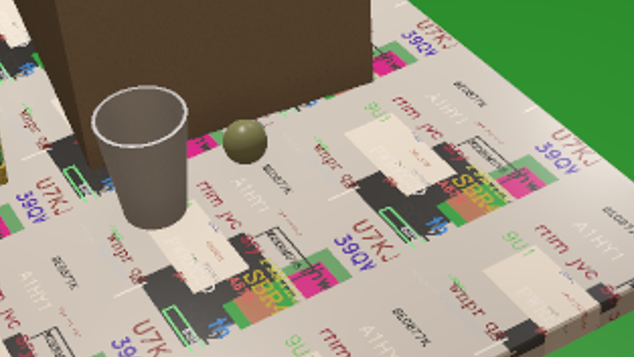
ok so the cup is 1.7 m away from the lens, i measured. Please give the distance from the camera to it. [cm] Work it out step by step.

Depth = 170.0 cm (as stated)
No estimate is needed, so the answer is 170.0 cm.
